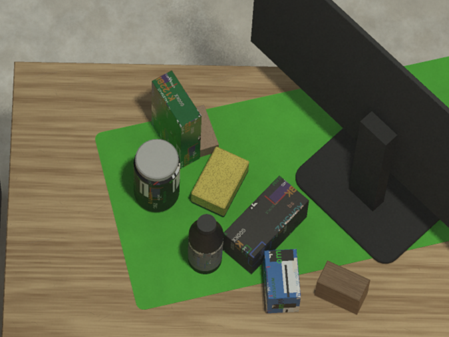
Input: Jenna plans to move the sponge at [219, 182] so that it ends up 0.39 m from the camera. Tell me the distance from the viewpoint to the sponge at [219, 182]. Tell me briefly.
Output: The range from the camera to the sponge at [219, 182] is 4.41 m.
